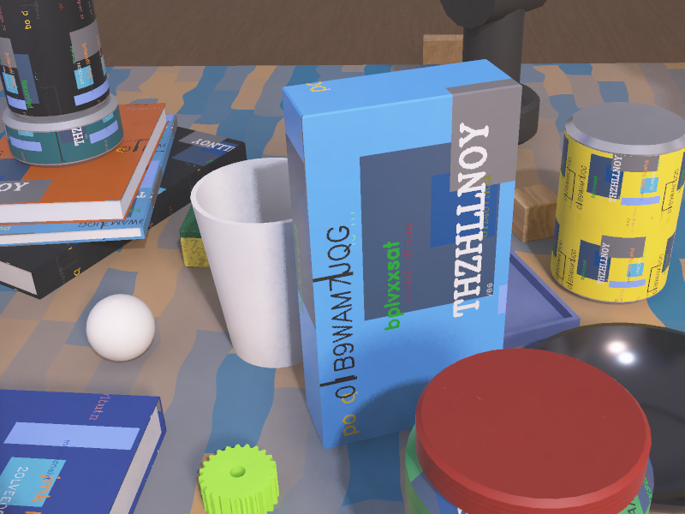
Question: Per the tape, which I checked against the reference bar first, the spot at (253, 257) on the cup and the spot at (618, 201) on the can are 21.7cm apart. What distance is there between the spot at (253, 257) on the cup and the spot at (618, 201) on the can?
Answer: 21.7cm

